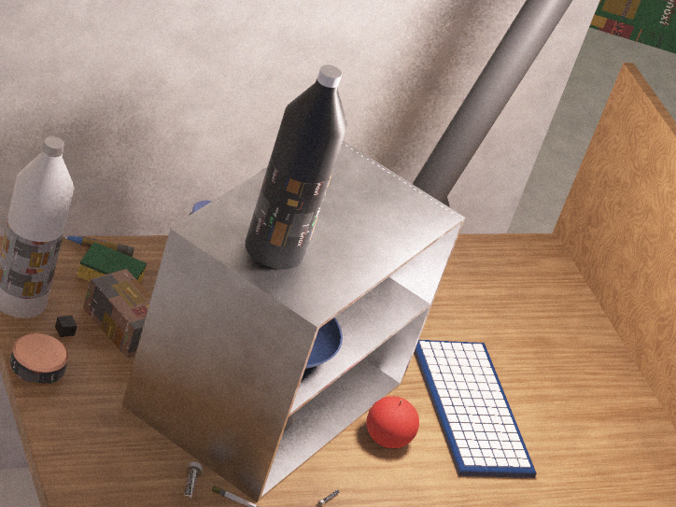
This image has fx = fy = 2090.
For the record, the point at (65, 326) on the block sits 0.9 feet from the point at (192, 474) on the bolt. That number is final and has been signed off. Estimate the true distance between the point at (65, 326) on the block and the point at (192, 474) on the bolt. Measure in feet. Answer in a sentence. No need to estimate: it's 0.9 feet.
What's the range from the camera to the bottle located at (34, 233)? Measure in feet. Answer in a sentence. That's 8.2 feet.
